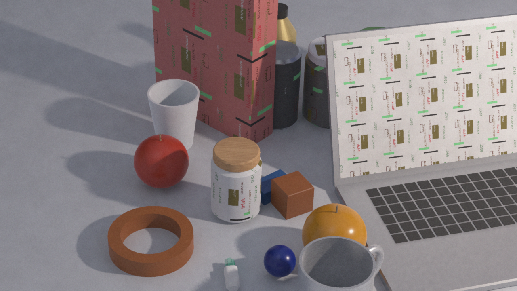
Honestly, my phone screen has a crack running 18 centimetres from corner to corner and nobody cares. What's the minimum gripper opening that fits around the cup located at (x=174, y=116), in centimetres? Around 6.4 centimetres
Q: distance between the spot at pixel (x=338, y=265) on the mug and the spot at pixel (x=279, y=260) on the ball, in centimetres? Around 7.1 centimetres
